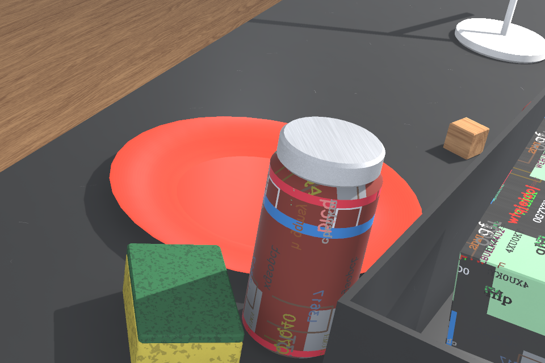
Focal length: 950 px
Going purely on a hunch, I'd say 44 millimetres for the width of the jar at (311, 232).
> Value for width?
About 63 millimetres across.
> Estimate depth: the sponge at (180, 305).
Maybe 539 millimetres.
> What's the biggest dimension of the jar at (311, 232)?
About 143 millimetres.
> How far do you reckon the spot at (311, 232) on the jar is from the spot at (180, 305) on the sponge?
About 87 millimetres apart.
